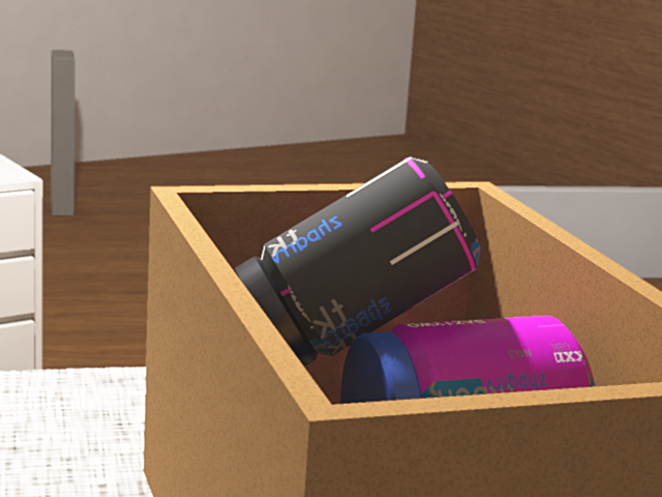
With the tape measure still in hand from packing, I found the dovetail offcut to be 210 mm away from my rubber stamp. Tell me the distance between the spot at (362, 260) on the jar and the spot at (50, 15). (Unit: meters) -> 3.504m
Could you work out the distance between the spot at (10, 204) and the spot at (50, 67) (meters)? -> 2.158m
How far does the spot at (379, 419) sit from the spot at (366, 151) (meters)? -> 4.089m
